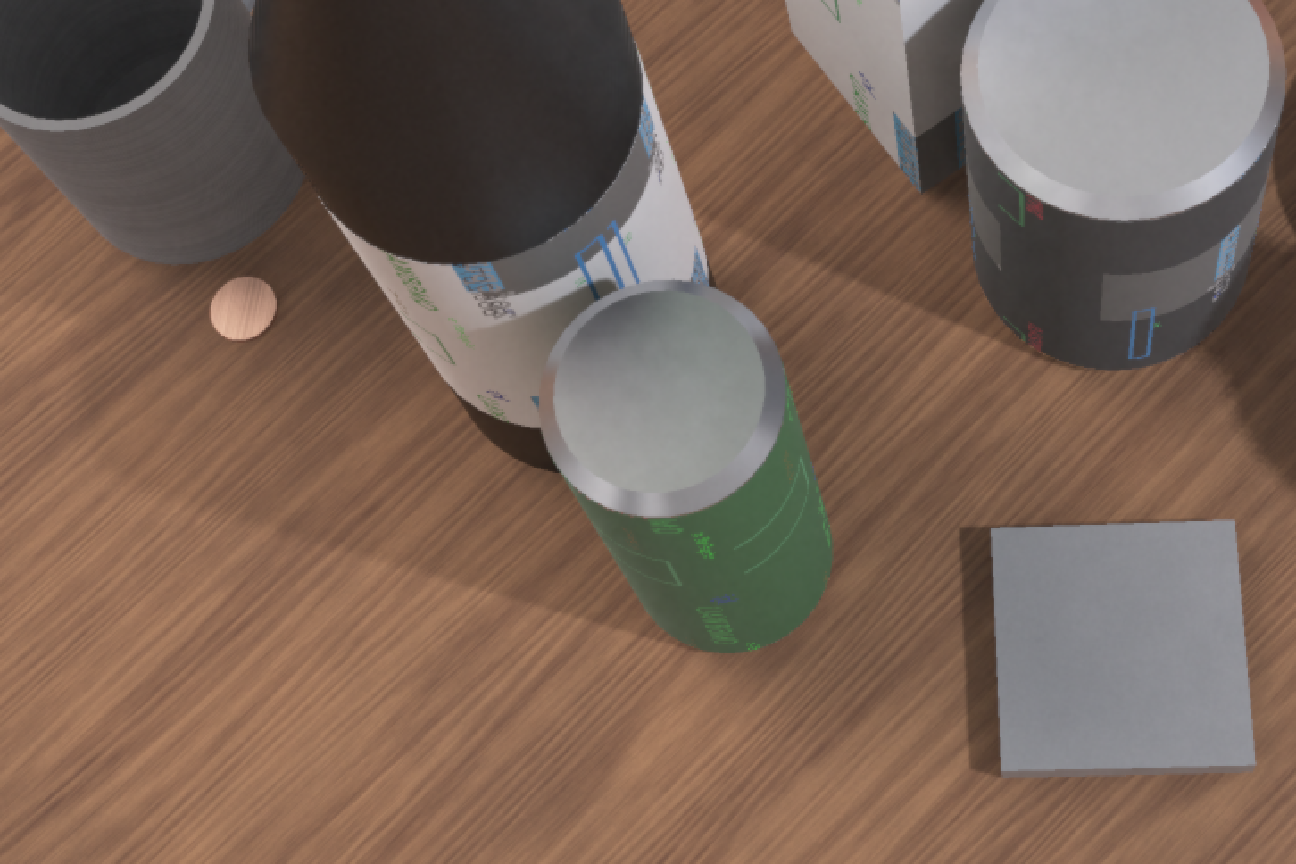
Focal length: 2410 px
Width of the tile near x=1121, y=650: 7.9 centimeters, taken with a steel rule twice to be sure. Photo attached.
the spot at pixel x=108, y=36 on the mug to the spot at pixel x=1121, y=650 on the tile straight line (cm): 42.5
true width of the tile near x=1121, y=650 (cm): 7.9
